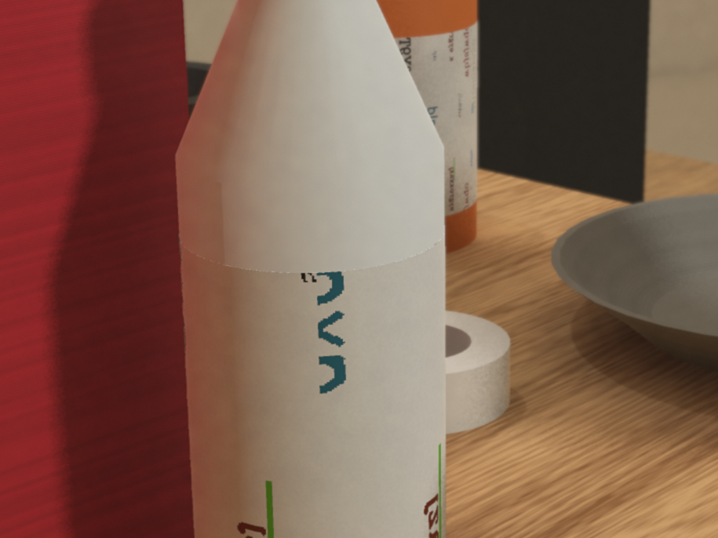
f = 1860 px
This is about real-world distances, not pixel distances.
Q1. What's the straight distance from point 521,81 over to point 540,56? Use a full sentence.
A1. Point 521,81 and point 540,56 are 31 mm apart.

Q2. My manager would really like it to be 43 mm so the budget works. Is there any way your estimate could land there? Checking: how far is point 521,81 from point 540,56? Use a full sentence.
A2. The 3D distance between point 521,81 and point 540,56 comes to 31 mm.

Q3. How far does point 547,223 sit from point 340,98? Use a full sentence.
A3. A straight line from point 340,98 to point 547,223 would be 380 mm long.

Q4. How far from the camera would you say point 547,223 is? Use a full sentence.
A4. Measured from the camera, point 547,223 is 737 mm away.

